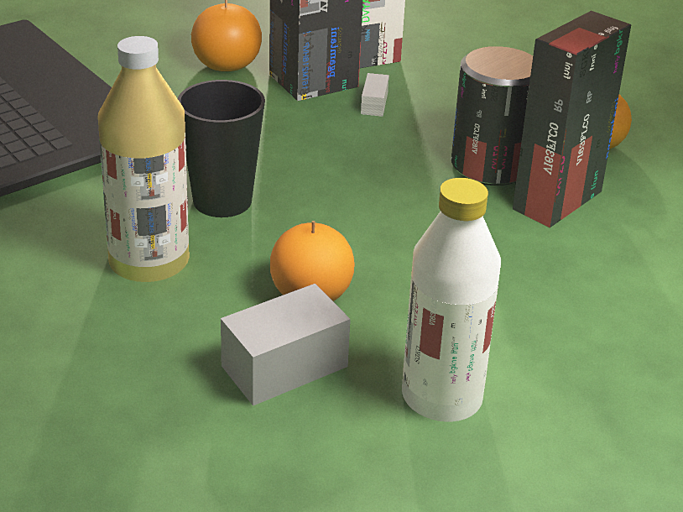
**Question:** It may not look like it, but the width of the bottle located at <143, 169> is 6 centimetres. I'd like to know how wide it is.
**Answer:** 6 centimetres

